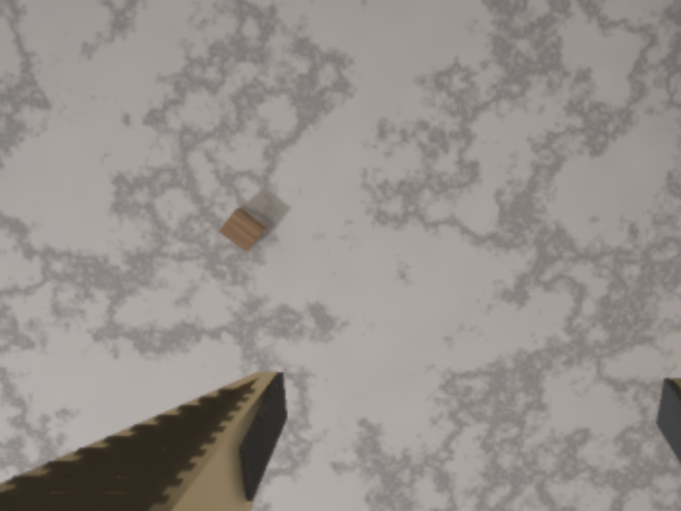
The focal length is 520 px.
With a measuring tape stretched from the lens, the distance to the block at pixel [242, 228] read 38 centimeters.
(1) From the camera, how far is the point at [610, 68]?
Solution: 32.9 centimeters
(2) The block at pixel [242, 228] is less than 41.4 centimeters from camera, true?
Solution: Yep
